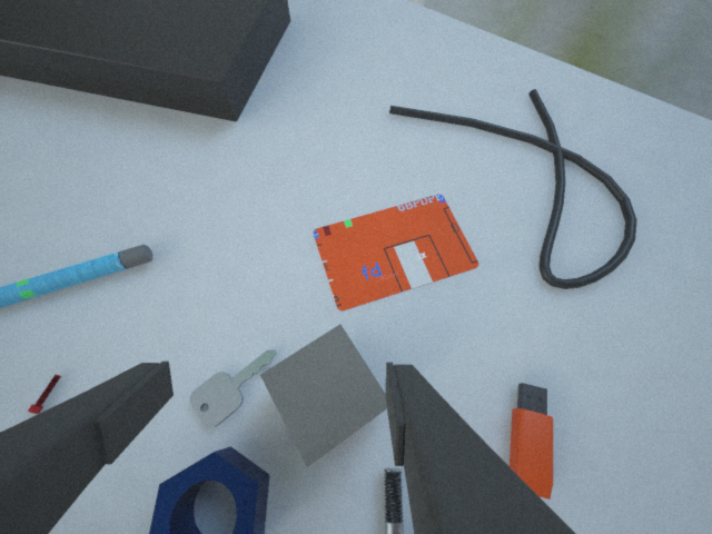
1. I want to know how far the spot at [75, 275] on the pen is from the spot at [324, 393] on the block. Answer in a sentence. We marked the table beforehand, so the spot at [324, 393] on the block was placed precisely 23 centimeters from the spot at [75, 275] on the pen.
I get 23 centimeters.
